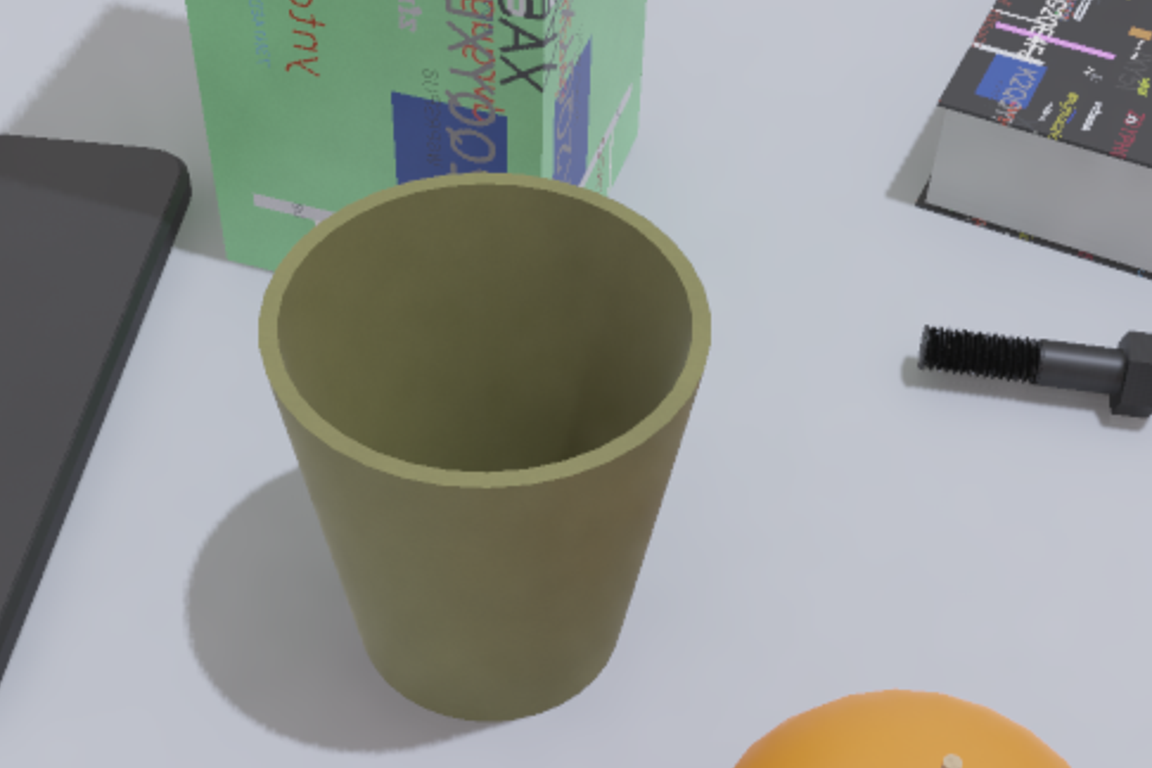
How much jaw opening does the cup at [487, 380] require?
65 mm

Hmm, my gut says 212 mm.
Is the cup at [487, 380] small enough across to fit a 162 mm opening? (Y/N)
Y

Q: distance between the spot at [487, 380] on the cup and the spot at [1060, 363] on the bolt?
123 mm

